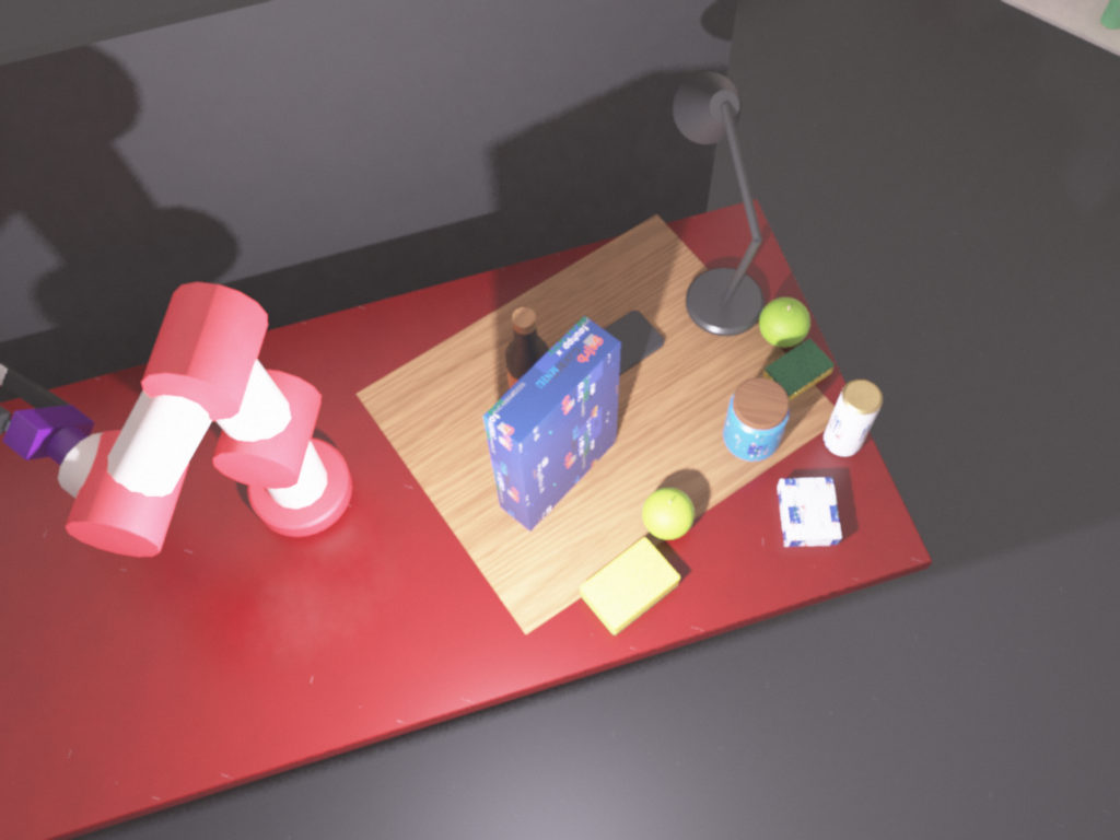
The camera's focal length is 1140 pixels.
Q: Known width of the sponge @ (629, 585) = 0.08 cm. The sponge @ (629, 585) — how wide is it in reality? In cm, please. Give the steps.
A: 0.08 cm can't be right, so I'll go by the picture.
Distance from the camera ≈ 148.1 cm
Edge pixels: (611, 562), (648, 609)
Size in pixels = √((648 - 611)² + (609 - 562)²) = 60 px
Physical size = distance from the camera × size in pixels / focal length = 148.1 × 60 / 1140 = 7.8 cm
